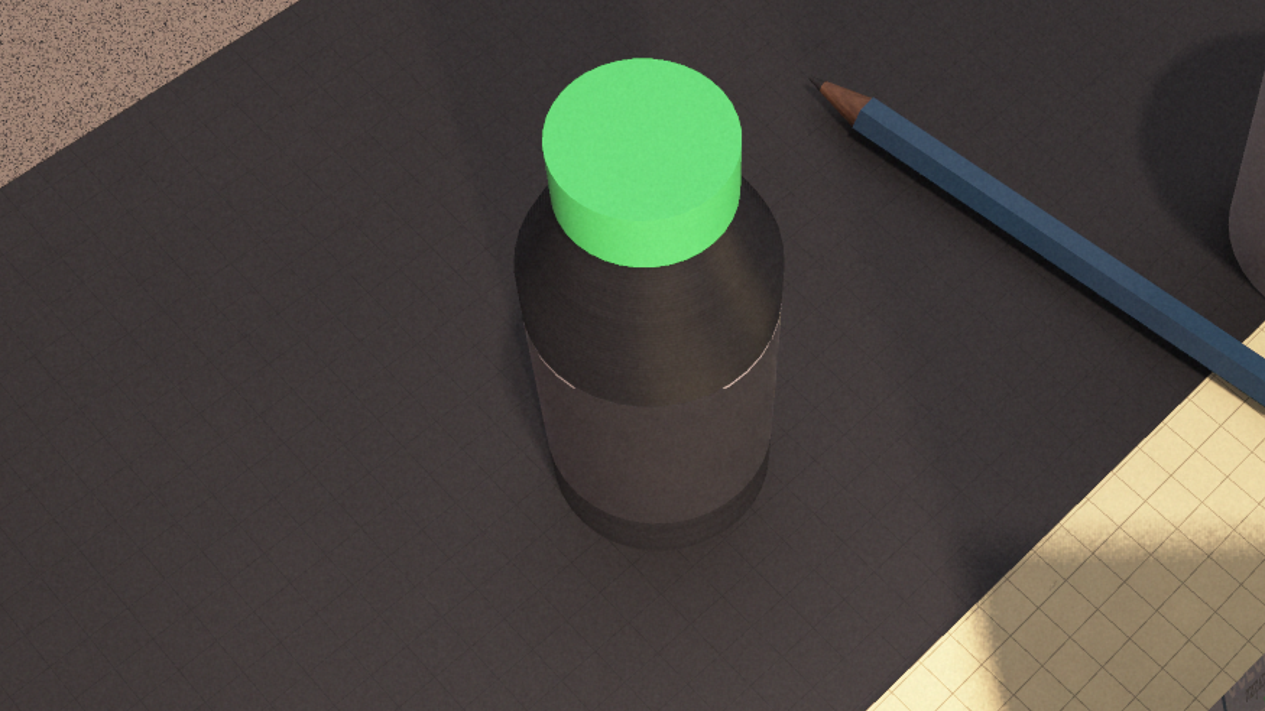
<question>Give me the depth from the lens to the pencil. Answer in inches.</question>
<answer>The pencil has a depth from the camera of 14 inches.</answer>
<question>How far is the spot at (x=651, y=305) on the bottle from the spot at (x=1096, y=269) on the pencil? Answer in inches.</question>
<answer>The direct distance between the spot at (x=651, y=305) on the bottle and the spot at (x=1096, y=269) on the pencil works out to 5.4 inches.</answer>
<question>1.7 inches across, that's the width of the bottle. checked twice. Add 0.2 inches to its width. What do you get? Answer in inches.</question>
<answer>That comes to 1.9 inches.</answer>
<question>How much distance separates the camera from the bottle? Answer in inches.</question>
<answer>The camera is separated from the bottle by 9.9 inches.</answer>
